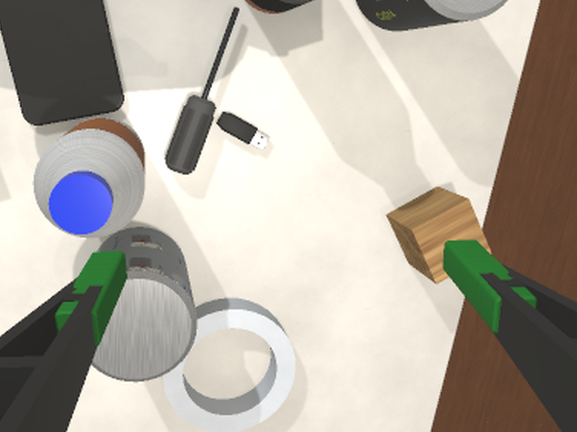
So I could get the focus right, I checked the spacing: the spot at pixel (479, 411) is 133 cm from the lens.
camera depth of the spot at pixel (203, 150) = 34 cm
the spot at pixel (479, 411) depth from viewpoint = 133 cm
